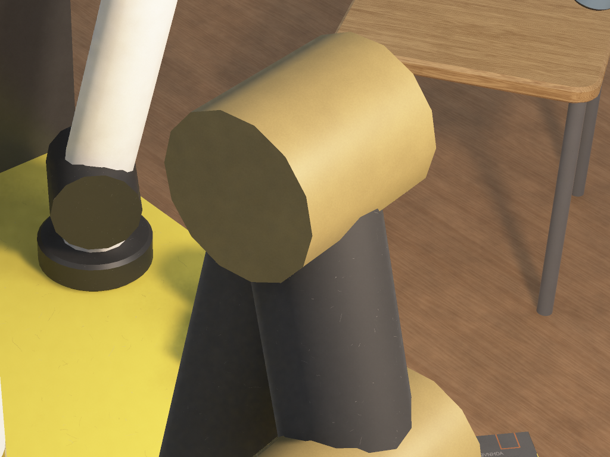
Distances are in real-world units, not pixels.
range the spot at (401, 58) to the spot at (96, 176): 111.8 cm
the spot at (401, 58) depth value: 275.4 cm
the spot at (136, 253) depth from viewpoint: 179.6 cm
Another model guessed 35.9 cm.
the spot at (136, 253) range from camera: 179.6 cm
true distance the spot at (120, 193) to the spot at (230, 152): 93.7 cm
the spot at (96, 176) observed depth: 172 cm
